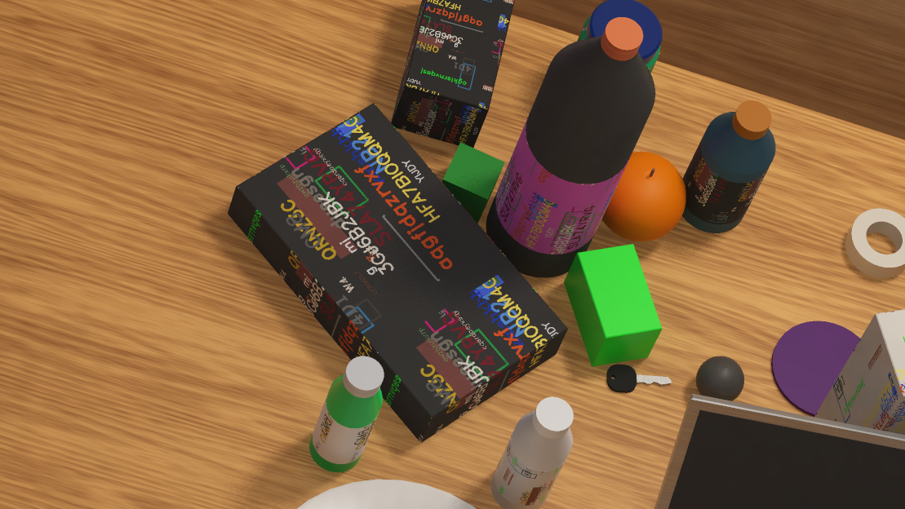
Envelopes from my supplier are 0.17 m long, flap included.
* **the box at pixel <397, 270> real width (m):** 0.15
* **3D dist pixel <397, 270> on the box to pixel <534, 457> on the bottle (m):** 0.22
